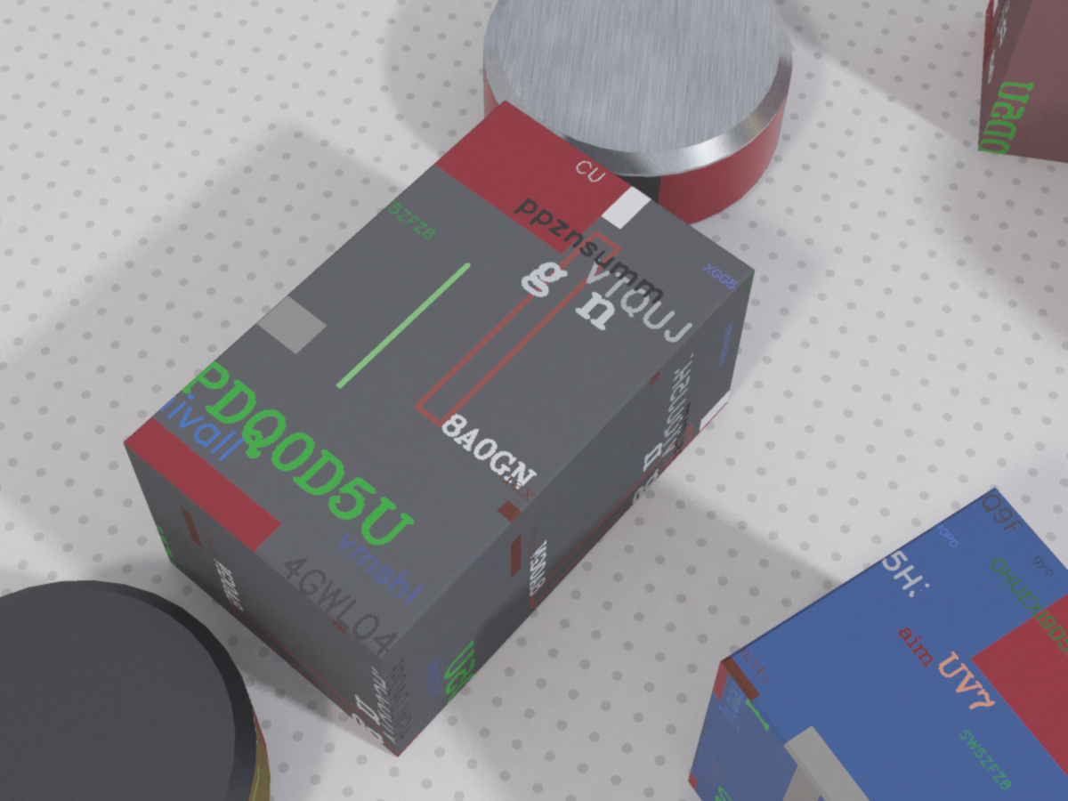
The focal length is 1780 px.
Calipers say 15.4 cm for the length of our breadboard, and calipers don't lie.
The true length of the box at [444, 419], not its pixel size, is 14 cm.
